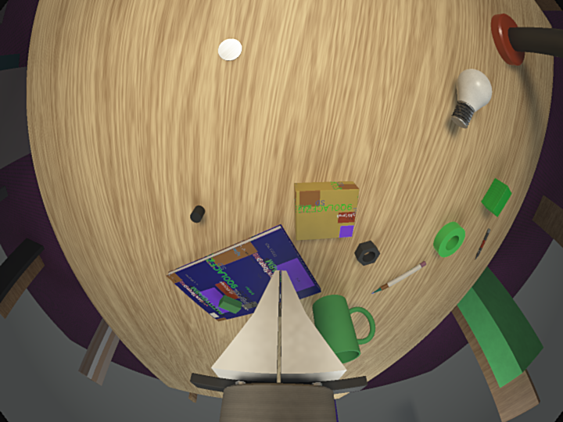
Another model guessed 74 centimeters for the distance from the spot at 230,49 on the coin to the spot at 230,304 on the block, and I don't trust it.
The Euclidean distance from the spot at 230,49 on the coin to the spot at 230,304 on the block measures 35.6 centimeters.
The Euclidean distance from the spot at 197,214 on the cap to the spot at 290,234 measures 12.3 centimeters.
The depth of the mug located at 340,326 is 29.8 centimeters.
